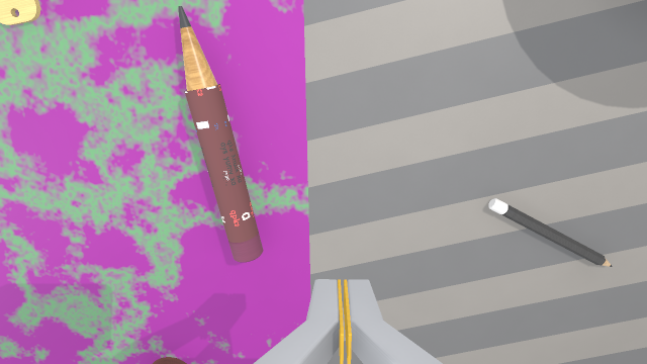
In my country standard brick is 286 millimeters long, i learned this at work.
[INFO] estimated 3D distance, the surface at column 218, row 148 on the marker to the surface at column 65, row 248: 125 millimeters
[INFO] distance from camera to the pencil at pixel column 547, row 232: 224 millimeters
